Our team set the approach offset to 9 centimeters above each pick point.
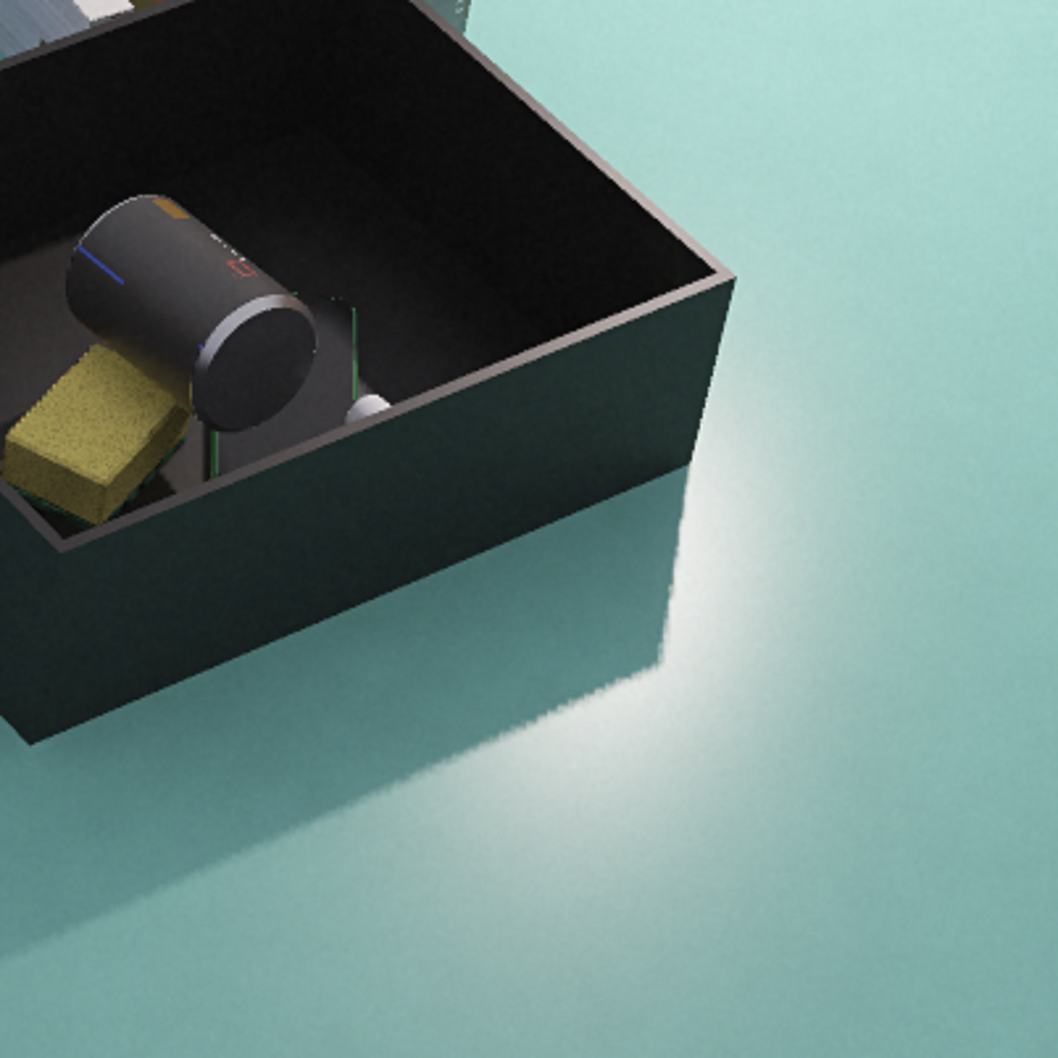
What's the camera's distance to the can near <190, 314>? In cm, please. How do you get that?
Actual size ≈ 7.2 cm
Endpoints: (143, 372), (238, 253)
Size in pixels = √((238 - 143)² + (372 - 253)²) = 152 px
Focal length ≈ 6210 px
Distance from the camera = focal length × actual size / size in pixels = 6210 × 7.2 / 152 = 294.2 cm
